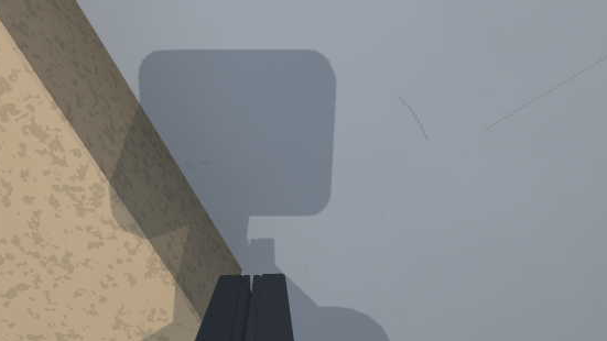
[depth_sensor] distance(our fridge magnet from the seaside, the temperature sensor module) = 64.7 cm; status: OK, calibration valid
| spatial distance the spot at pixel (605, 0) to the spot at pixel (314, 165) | 9.9 cm |
